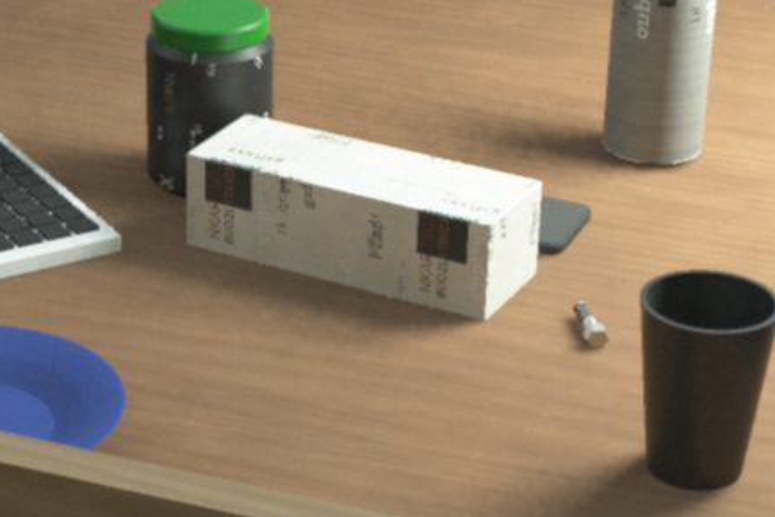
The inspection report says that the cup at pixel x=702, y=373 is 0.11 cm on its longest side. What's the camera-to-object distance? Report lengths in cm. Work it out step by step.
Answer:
0.11 cm can't be right, so I'll go by the picture.
Actual size ≈ 11.4 cm
Edges: (710, 270), (710, 489)
Apparent size = 489 - 270 = 219 px
Focal length ≈ 2520 px
Distance = focal length · actual size / apparent size = 2520 · 11.4 / 219 = 131.2 cm
